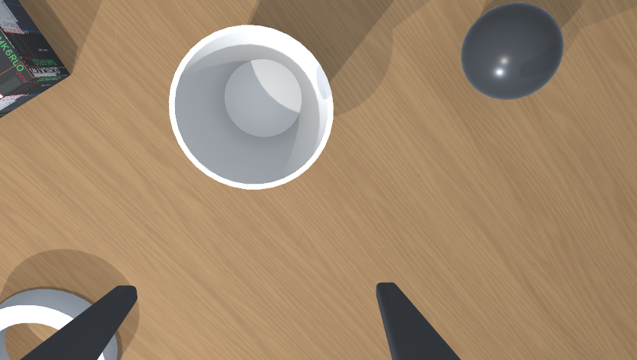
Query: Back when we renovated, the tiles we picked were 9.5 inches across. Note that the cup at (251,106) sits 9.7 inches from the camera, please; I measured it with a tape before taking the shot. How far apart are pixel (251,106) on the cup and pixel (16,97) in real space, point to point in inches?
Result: 4.7
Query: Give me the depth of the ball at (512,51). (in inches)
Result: 8
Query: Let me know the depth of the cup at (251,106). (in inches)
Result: 9.7
